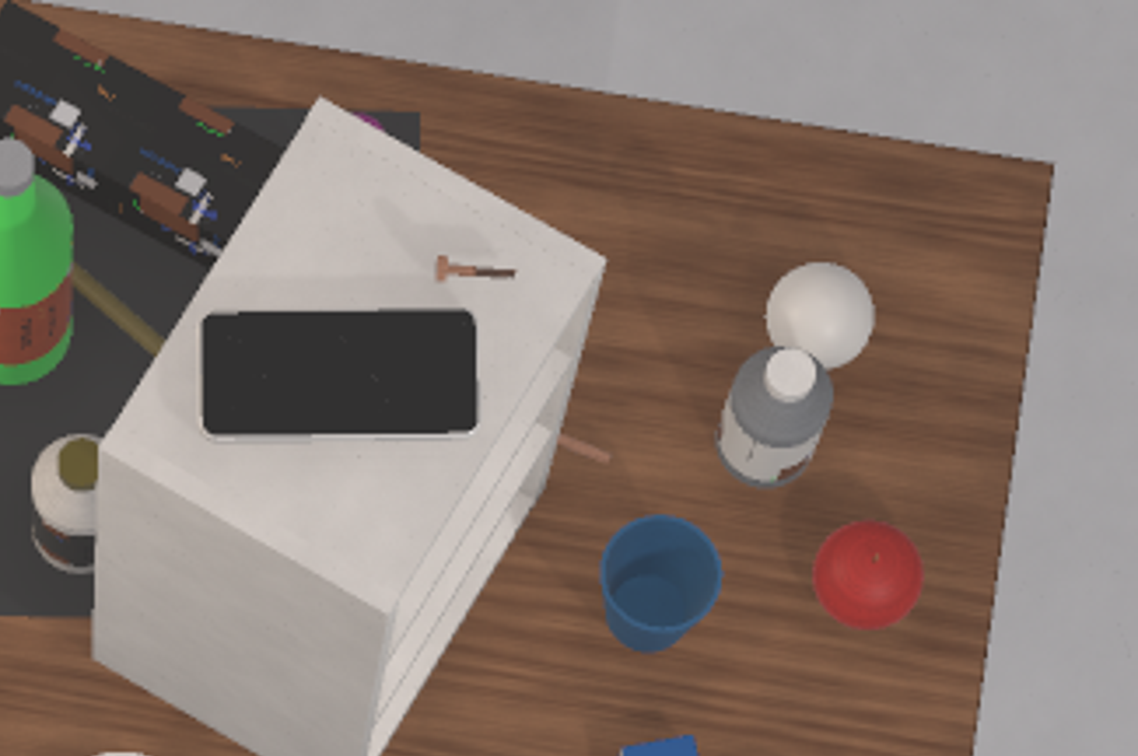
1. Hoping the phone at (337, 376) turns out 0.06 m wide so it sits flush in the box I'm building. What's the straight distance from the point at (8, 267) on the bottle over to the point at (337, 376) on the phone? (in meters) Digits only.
0.34
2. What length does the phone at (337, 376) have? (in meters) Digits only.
0.15
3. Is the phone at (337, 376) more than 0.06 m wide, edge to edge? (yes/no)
Yes
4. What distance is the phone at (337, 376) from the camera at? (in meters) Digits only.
3.34
